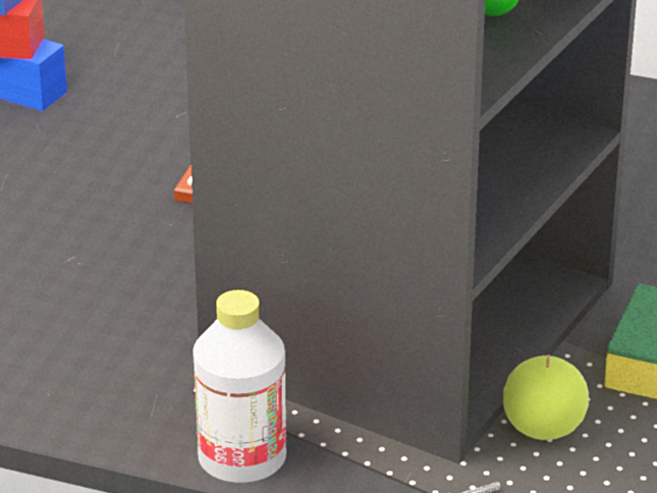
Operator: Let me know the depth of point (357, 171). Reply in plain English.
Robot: The camera depth at point (357, 171) is 5.3 feet.
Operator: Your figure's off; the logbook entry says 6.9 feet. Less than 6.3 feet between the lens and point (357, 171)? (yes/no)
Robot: No.
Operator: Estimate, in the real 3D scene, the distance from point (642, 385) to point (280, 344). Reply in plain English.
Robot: Point (642, 385) and point (280, 344) are 1.3 feet apart.
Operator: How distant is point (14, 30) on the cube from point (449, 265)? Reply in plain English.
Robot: The 3D distance between point (14, 30) on the cube and point (449, 265) comes to 2.7 feet.
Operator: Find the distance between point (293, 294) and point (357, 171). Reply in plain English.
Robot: Point (293, 294) and point (357, 171) are 0.6 feet apart.
